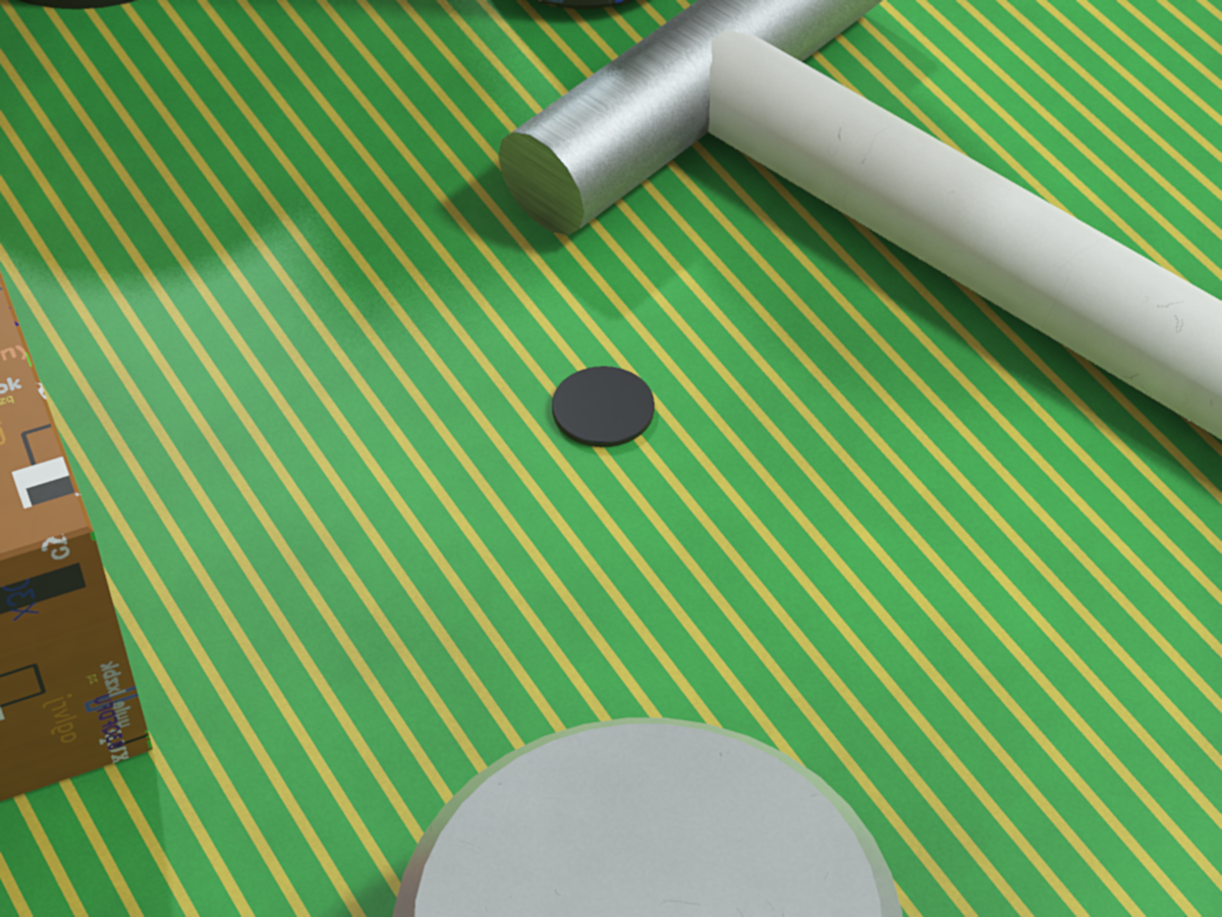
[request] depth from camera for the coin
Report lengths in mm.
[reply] 508 millimeters
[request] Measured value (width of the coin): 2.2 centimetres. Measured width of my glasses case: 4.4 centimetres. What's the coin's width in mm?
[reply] 22 millimeters
